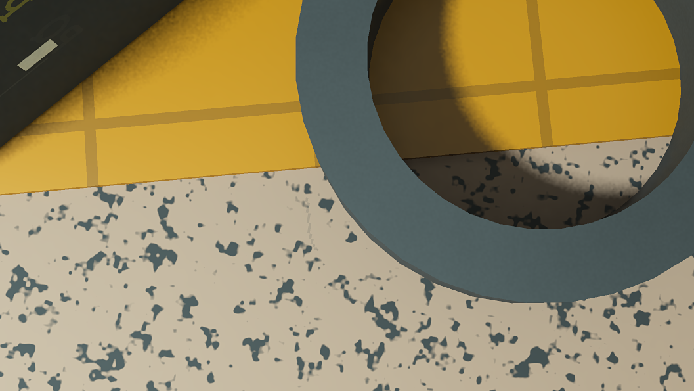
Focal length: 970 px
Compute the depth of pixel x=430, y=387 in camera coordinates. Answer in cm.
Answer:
23 cm
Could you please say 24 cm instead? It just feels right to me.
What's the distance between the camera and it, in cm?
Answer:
23 cm
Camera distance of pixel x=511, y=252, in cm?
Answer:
20.6 cm
